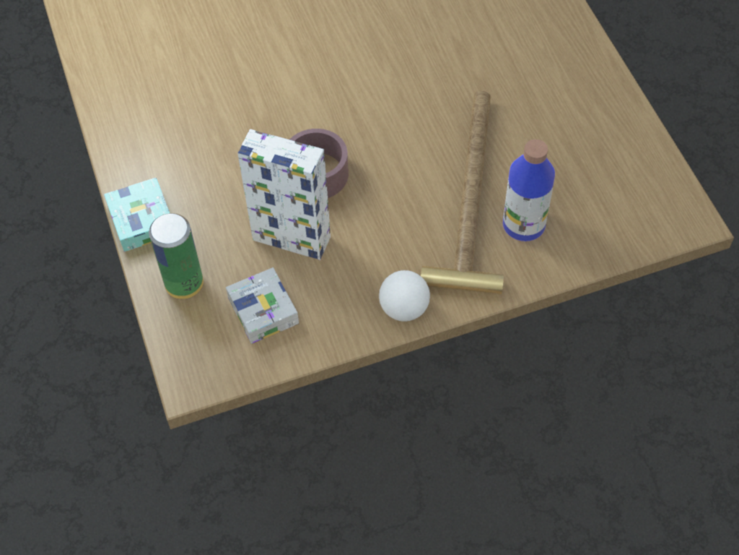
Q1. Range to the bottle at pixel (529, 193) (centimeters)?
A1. Around 159 cm

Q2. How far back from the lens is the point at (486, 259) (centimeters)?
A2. Around 167 cm

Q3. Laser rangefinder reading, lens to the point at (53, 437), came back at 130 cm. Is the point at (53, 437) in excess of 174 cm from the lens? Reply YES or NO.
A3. NO

